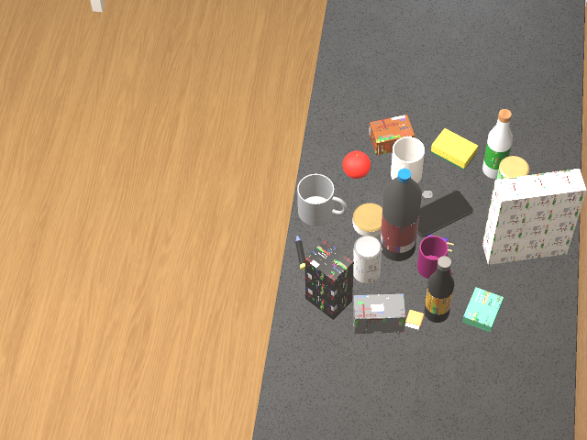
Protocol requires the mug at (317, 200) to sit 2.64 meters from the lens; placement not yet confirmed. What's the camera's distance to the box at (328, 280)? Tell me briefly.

It's roughly 2.9 meters from the lens.

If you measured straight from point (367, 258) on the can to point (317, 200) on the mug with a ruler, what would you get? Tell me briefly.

~0.29 meters

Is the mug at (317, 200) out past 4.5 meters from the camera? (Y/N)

N.

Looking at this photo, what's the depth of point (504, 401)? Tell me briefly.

2.92 meters, roughly.

